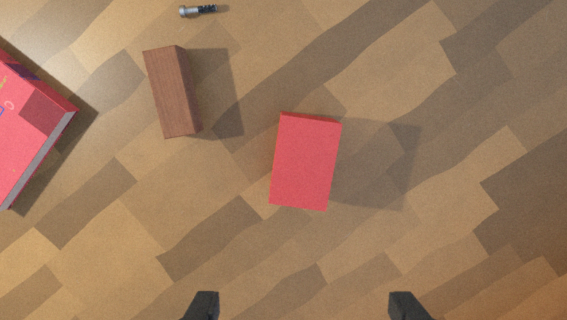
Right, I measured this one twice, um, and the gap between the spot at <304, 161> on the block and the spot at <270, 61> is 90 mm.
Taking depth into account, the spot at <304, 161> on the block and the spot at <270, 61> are 90 mm apart.
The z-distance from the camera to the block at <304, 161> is 237 mm.
